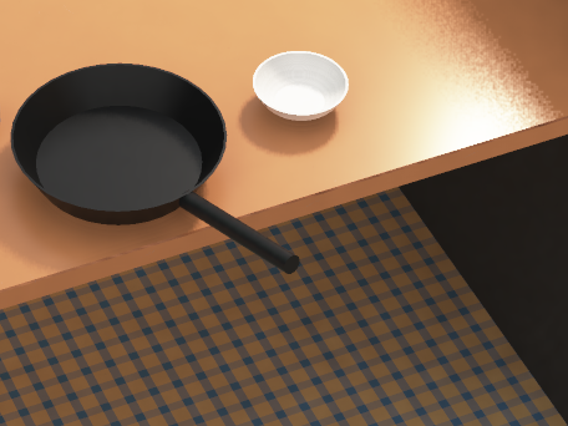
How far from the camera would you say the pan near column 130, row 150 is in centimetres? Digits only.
293

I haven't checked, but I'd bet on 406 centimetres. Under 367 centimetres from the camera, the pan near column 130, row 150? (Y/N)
Y.

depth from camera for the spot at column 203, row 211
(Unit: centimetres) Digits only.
281

